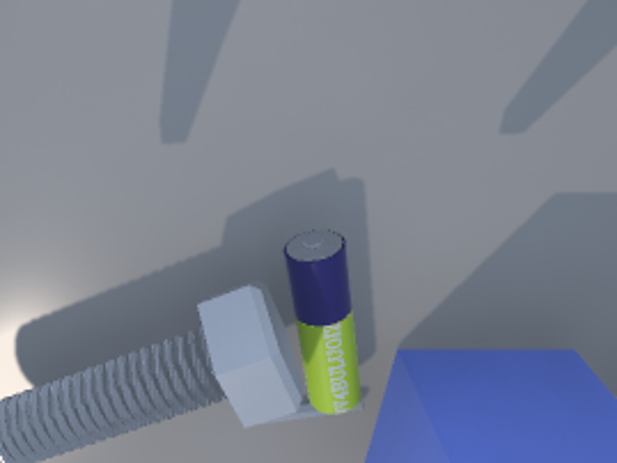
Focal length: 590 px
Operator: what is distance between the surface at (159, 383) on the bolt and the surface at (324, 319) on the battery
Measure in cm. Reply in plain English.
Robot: The direct distance between the surface at (159, 383) on the bolt and the surface at (324, 319) on the battery works out to 4.2 cm.
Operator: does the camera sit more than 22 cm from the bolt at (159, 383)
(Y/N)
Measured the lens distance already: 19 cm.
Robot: N
